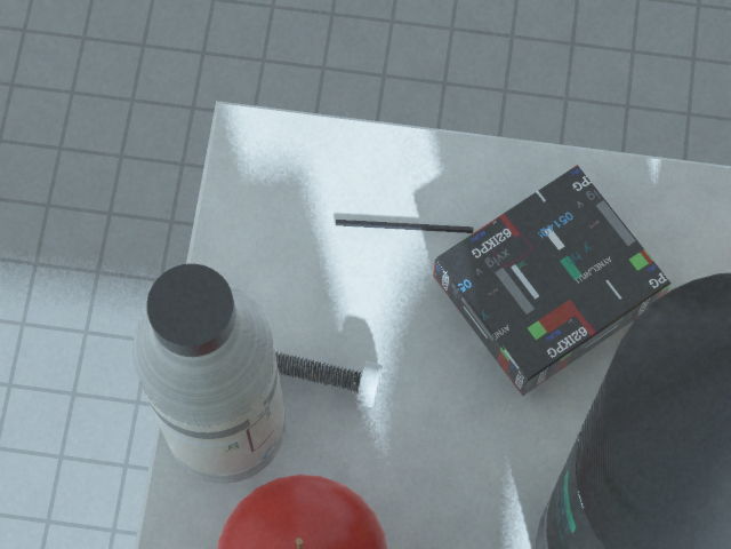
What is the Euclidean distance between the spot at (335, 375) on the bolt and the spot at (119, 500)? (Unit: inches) Looks like 29.5 in.
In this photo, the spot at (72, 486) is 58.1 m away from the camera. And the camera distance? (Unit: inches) Roughly 58.1 in. The 58.1 m figure must have the wrong number or unit.
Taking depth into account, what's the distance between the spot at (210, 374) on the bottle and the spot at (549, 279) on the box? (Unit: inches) Close to 7.4 in.
